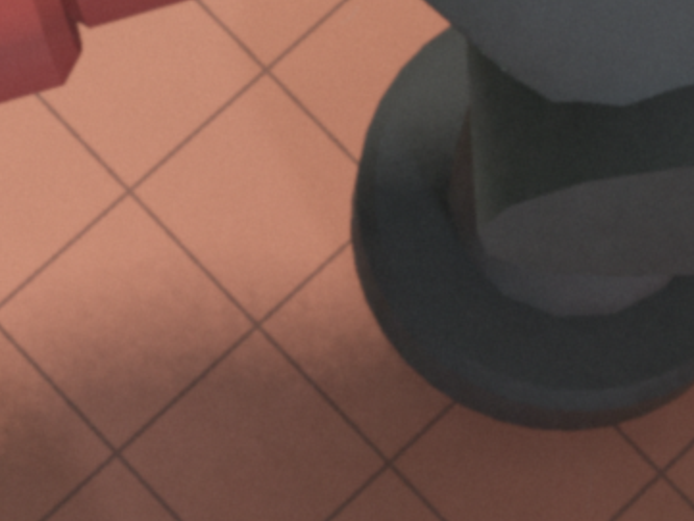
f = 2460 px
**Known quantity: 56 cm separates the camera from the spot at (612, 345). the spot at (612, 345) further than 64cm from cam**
No

